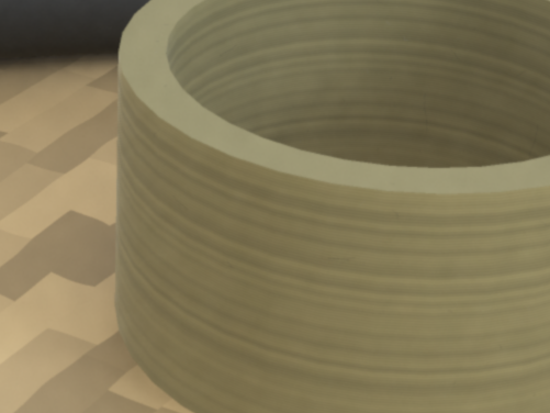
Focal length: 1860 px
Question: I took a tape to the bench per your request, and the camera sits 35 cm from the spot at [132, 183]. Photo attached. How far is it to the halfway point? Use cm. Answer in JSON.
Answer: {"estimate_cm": 17.5}

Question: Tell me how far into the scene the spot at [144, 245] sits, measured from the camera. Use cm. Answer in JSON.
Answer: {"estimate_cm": 35}

